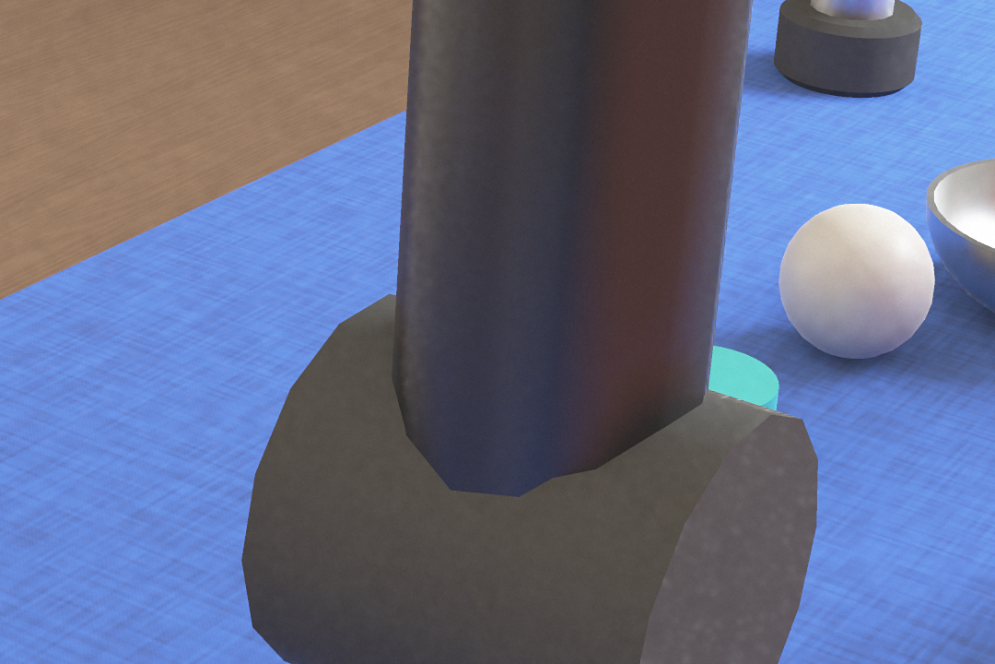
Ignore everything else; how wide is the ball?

The ball has a width of 55 millimetres.

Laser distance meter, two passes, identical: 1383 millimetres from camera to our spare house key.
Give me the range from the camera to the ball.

In camera coordinates, the ball has a depth of 880 millimetres.

